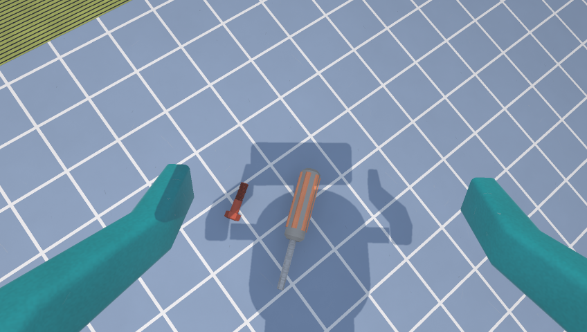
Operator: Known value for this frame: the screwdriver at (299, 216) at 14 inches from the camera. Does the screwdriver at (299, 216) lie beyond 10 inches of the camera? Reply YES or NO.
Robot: YES.
